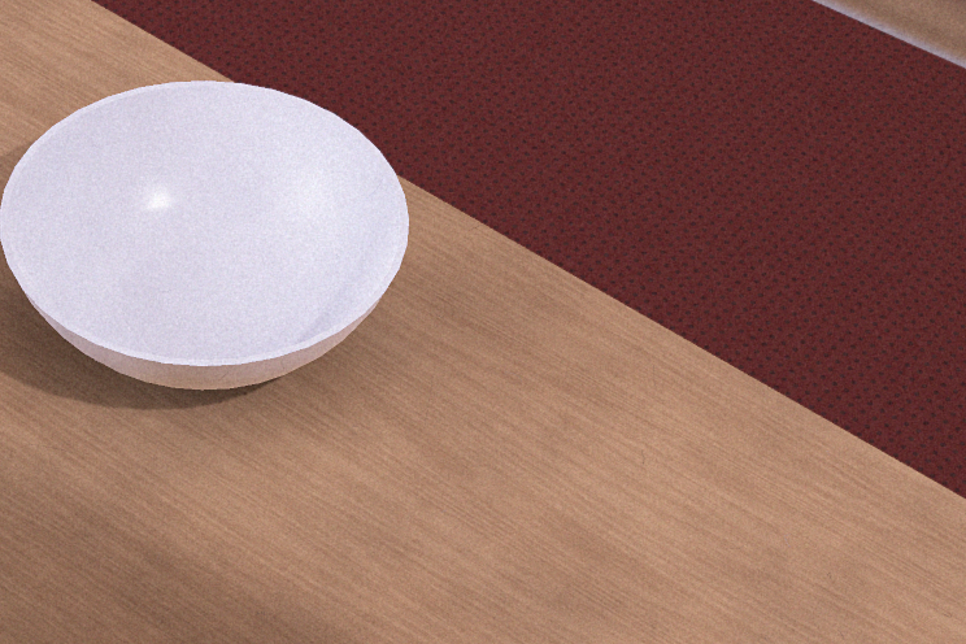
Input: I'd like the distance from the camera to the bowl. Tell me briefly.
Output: Along the camera's viewing axis, the bowl is 120cm out.
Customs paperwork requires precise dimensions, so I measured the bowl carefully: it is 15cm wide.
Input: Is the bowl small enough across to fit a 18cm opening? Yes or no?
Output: Yes.
